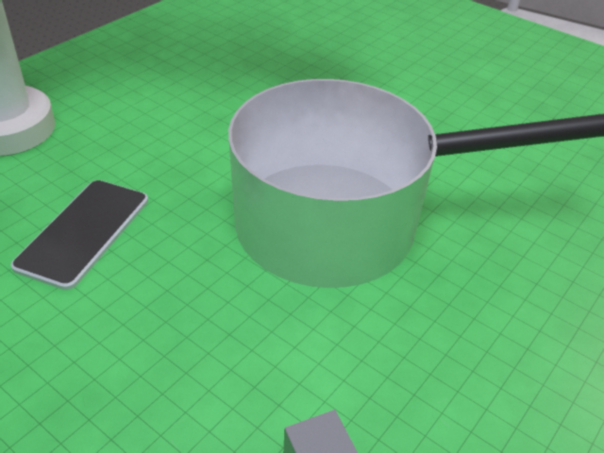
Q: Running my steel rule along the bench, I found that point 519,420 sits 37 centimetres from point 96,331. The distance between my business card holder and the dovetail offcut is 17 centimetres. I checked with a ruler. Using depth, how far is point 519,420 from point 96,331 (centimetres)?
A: 37 centimetres
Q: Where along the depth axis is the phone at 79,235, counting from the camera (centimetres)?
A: 67 centimetres
